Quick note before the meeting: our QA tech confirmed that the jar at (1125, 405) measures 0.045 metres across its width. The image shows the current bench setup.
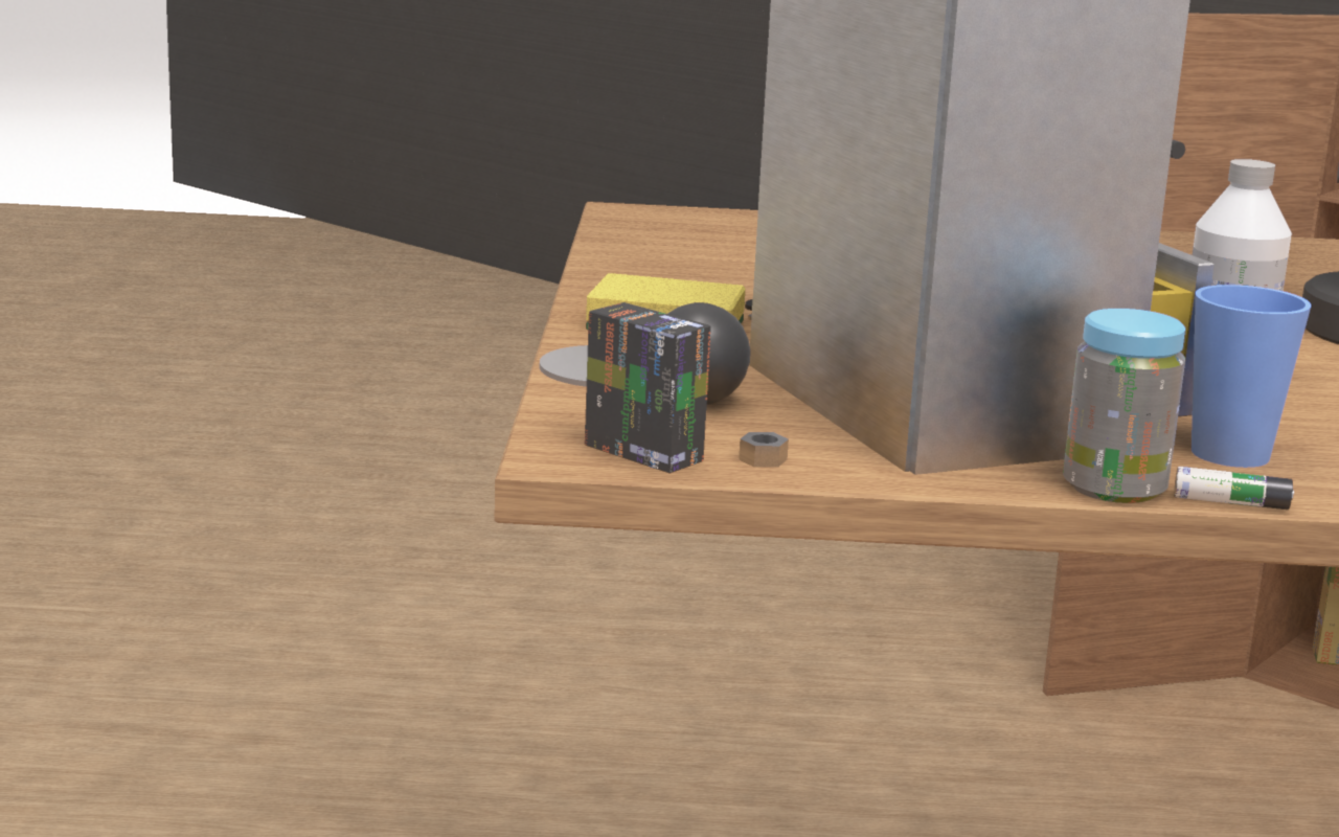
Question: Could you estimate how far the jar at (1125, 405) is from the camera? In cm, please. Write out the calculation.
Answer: Real size ~ 4.5 cm (your figure)
Edges: (1071, 399), (1178, 412)
Size in the image = sqrt((1178 - 1071)**2 + (412 - 399)**2) = 108 px
Focal length ~ 1920 px
Depth = focal length * real size / size in the image = 1920 * 4.5 / 108 = 80.0 cm
